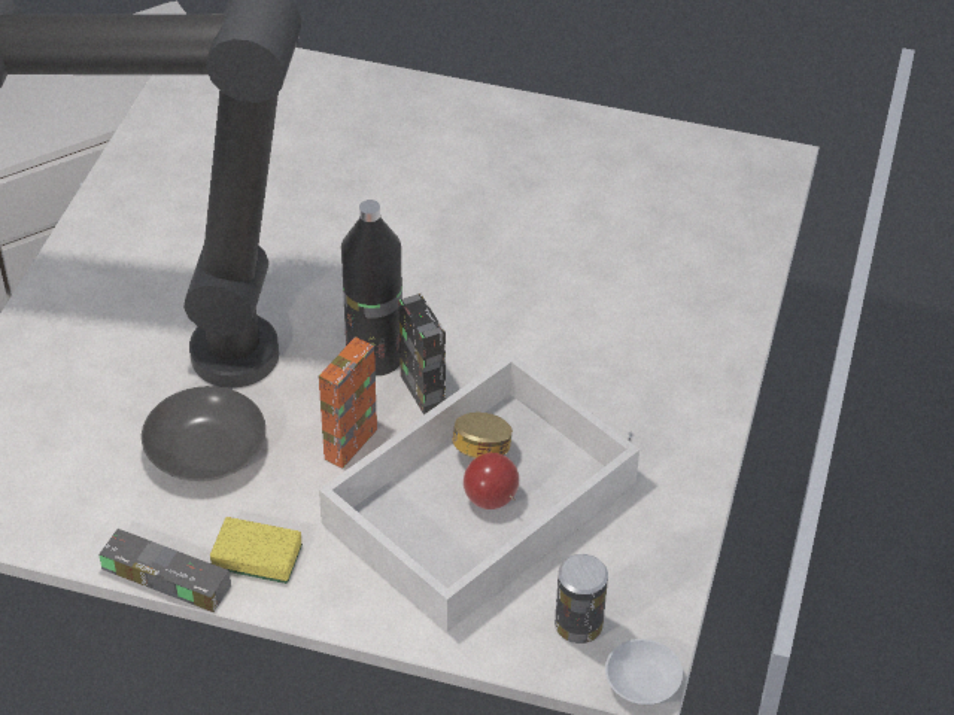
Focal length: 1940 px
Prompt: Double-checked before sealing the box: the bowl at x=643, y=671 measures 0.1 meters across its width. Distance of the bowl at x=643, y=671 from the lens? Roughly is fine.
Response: about 2.6 meters

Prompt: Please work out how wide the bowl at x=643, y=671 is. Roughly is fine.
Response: 0.1 meters

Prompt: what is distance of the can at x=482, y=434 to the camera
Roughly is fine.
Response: about 2.8 meters

